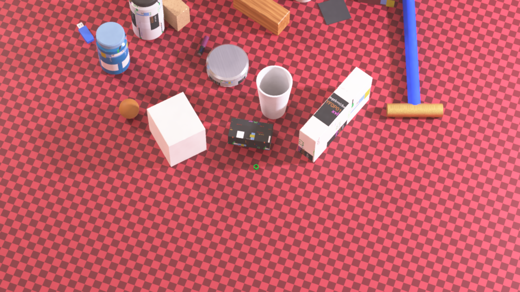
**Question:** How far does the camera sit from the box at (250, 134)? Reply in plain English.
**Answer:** Roughly 2.64 metres.

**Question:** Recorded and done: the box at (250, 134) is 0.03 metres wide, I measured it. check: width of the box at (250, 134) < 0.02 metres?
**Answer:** No.

